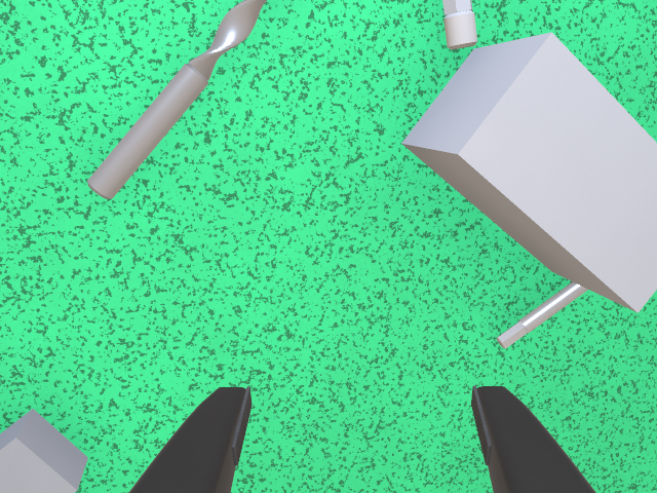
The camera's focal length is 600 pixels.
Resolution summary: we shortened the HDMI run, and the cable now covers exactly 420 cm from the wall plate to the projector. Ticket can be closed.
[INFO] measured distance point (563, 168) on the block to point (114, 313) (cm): 14
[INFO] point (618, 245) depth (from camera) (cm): 16
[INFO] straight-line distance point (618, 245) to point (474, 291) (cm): 6
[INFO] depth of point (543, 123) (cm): 15
